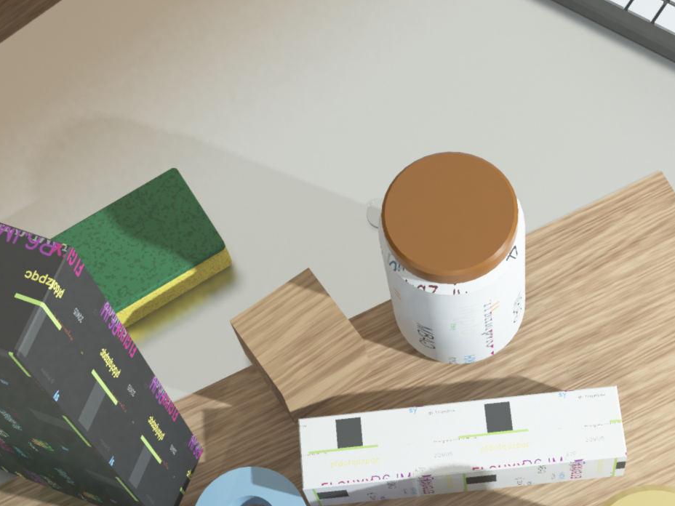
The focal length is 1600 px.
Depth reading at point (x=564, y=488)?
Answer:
895 mm
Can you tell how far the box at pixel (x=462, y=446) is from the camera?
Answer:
871 mm
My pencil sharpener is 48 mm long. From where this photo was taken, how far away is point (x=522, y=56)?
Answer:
1011 mm
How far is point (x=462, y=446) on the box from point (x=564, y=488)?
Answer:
70 mm
